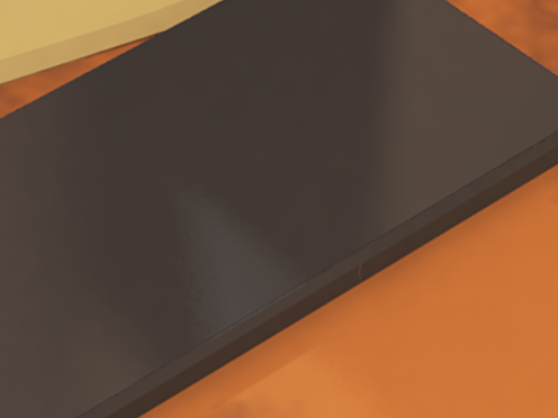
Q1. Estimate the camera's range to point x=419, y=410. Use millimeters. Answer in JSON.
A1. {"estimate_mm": 611}

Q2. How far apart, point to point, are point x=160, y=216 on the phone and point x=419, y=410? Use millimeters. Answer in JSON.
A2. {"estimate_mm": 64}

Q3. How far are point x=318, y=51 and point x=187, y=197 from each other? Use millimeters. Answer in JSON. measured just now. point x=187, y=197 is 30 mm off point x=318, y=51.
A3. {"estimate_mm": 30}

